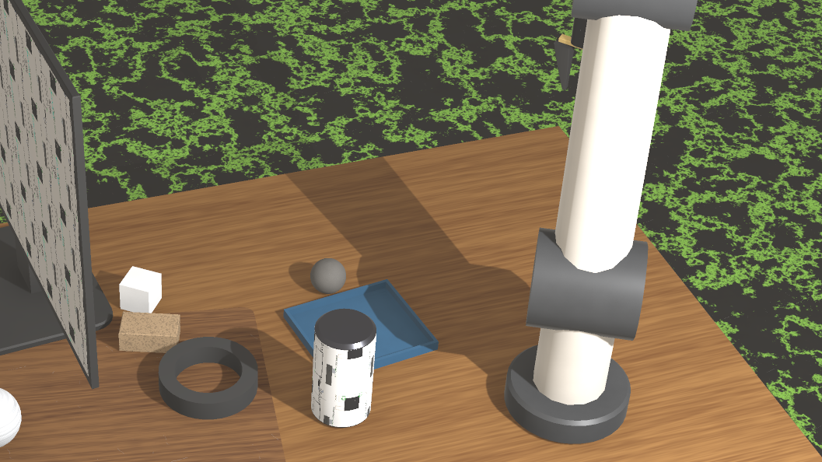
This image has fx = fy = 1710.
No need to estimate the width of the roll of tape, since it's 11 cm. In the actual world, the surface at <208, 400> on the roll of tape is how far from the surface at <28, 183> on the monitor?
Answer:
I get 31 cm.
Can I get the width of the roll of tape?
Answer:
11 cm wide.
